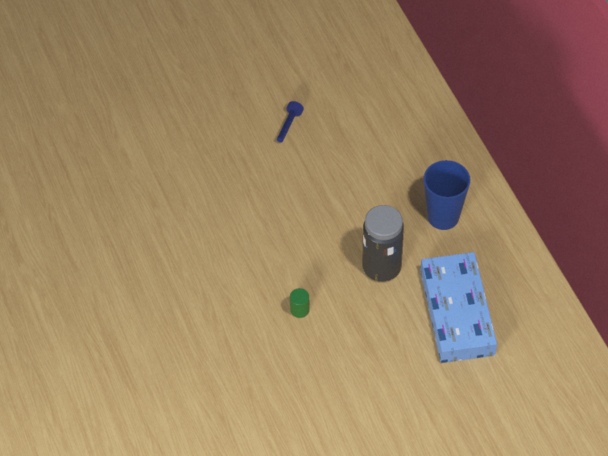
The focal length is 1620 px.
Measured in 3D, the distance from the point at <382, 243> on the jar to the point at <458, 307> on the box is 0.16 m.
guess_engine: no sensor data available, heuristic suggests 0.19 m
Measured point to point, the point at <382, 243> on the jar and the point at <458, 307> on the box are 0.16 m apart.
